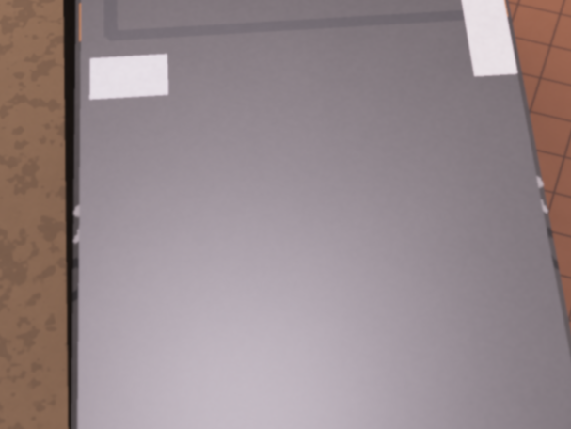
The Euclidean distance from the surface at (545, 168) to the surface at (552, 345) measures 13 cm.
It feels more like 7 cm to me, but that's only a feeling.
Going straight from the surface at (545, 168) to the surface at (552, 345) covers 13 cm.
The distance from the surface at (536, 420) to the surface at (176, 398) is 4 cm.
